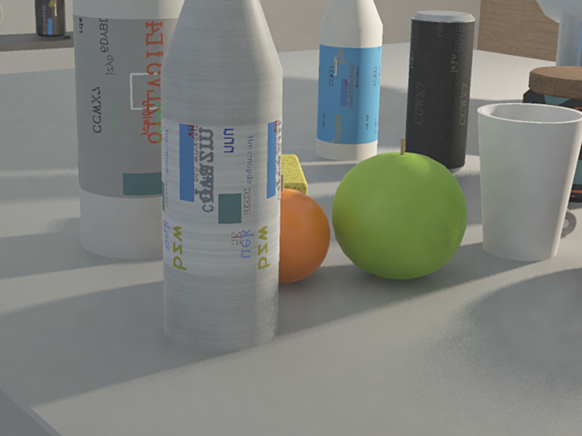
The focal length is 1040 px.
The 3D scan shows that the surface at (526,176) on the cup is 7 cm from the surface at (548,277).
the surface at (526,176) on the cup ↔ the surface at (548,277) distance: 7 cm
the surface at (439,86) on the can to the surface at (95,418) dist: 55 cm
